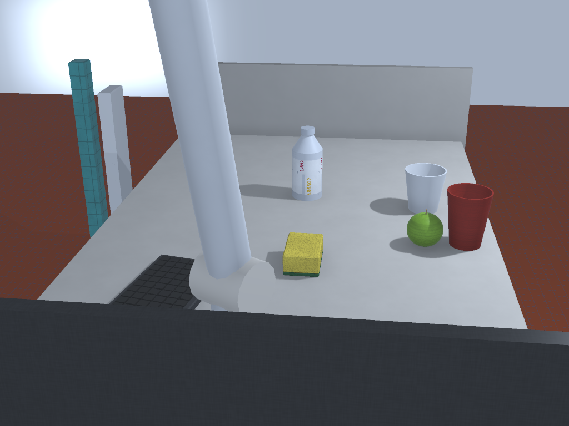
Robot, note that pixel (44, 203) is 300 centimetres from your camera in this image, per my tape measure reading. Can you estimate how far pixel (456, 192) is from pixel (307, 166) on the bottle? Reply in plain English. The straight-line distance between pixel (307, 166) on the bottle and pixel (456, 192) is 25.9 centimetres.
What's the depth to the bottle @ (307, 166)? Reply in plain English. Along the camera's viewing axis, the bottle @ (307, 166) is 117.2 centimetres out.
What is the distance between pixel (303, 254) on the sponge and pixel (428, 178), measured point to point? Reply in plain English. The vector from pixel (303, 254) on the sponge to pixel (428, 178) has a length of 28.1 centimetres.
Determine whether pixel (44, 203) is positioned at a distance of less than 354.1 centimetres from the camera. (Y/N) Y
